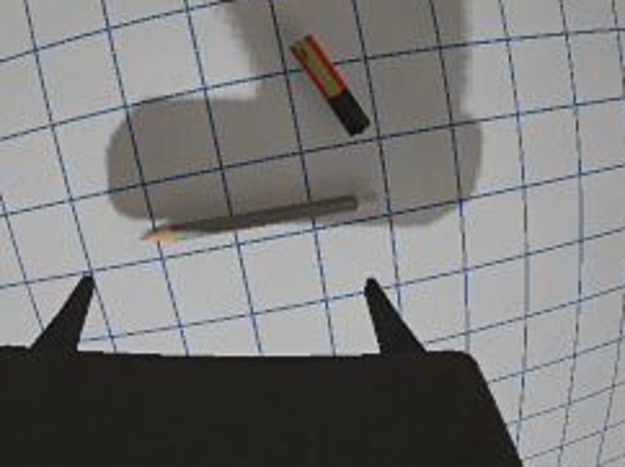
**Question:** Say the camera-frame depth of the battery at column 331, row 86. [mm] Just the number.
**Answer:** 200

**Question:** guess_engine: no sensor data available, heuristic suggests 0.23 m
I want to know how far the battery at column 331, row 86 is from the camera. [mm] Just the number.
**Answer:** 200

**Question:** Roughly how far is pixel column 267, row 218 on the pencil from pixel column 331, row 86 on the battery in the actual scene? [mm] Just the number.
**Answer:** 60

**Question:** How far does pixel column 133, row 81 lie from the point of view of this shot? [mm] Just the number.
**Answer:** 199

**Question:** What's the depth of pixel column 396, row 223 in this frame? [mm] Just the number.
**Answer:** 231

